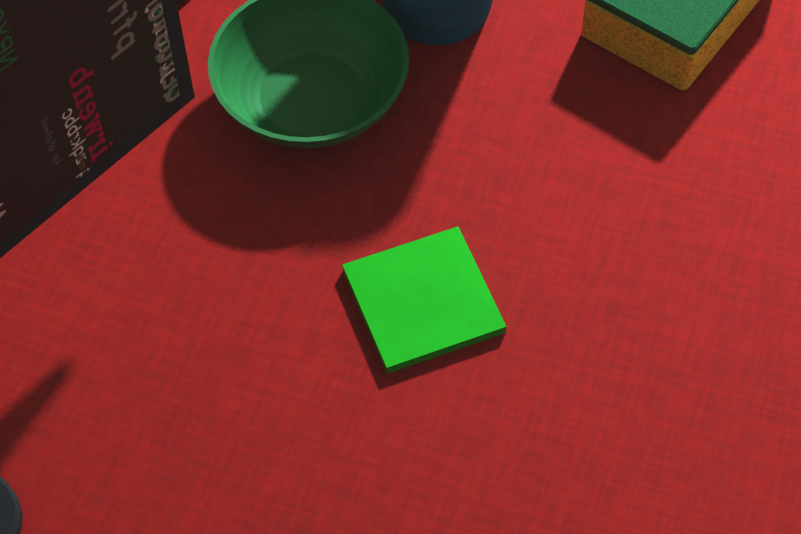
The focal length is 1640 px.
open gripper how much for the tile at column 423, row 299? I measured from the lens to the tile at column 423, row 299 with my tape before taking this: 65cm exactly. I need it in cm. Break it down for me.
Depth = 65.0 cm, as given
Edges: (363, 319), (483, 278)
Apparent size = sqrt((483 - 363)**2 + (319 - 278)**2) = 127 px
Real size = depth * apparent size / focal length = 65.0 * 127 / 1640 = 5.0 cm
